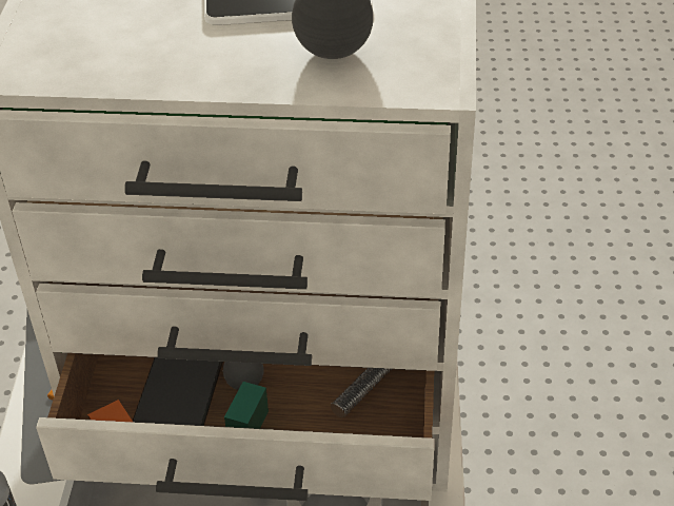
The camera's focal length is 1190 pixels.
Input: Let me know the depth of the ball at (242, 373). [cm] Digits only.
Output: 123.4
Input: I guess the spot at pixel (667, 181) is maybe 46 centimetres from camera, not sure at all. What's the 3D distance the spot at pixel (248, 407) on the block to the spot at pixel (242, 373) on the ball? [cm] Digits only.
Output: 4.8
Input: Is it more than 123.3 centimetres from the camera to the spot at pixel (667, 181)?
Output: yes
